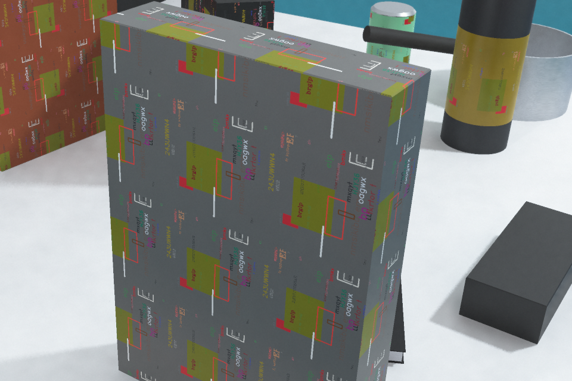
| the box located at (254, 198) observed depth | 52 cm. |
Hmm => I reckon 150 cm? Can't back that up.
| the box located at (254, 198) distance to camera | 52 cm. |
